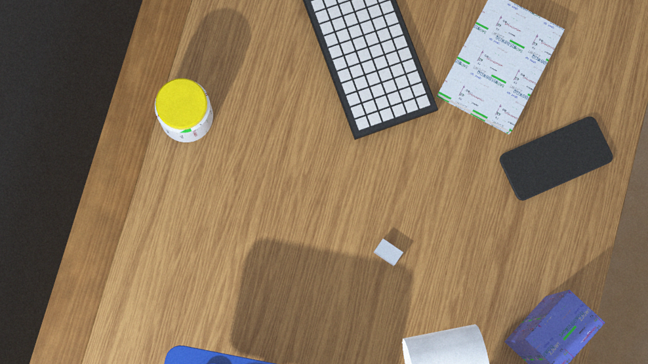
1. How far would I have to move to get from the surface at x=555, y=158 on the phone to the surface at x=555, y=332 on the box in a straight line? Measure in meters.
The Euclidean distance from the surface at x=555, y=158 on the phone to the surface at x=555, y=332 on the box measures 0.3 m.
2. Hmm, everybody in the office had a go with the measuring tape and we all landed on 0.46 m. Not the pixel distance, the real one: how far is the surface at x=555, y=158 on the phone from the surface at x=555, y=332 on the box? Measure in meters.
The segment joining the surface at x=555, y=158 on the phone and the surface at x=555, y=332 on the box has a length of 0.46 m.
